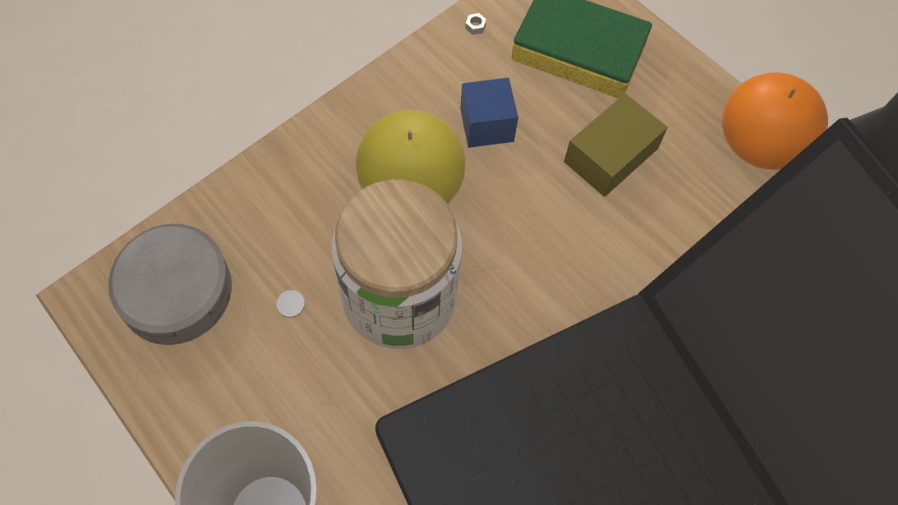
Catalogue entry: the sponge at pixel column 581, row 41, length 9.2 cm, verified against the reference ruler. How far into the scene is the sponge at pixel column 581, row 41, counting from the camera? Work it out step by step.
Real span ~ 9.2 cm (your figure)
Opposite edges: (523, 20), (637, 61)
Span in the image = sqrt((637 - 523)**2 + (61 - 20)**2) = 121 px
Focal length ~ 920 px
Distance from the camera = focal length * real span / span in the image = 920 * 9.2 / 121 = 70.0 cm
